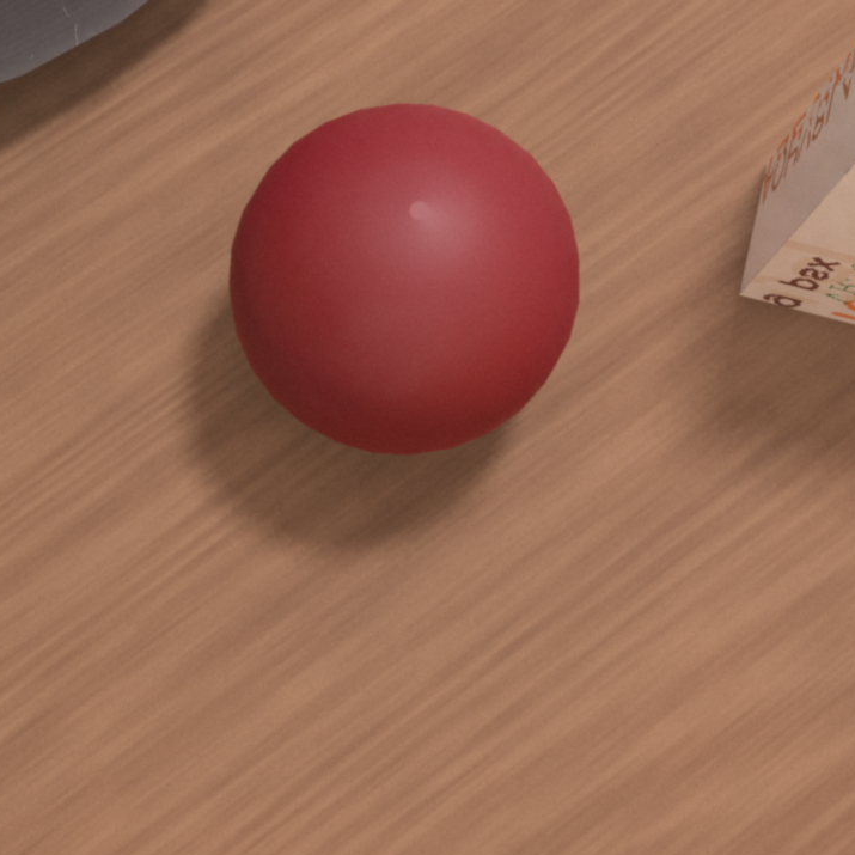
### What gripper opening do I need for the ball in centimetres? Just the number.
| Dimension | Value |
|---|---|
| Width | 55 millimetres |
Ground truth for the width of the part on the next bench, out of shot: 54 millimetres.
5.5

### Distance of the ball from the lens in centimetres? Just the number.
21.5

